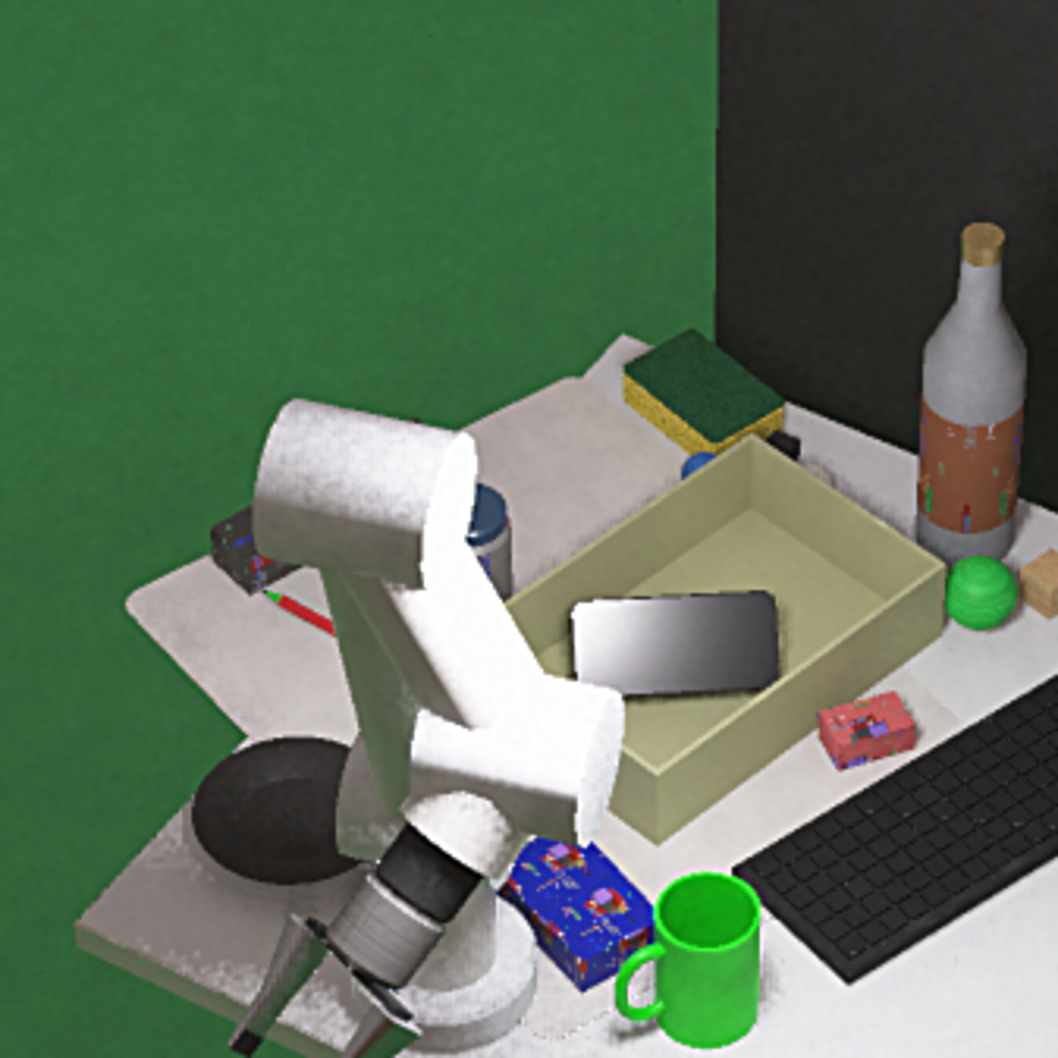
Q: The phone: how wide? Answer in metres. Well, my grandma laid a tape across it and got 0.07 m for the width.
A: 0.07
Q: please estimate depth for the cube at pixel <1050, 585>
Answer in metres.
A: 3.62
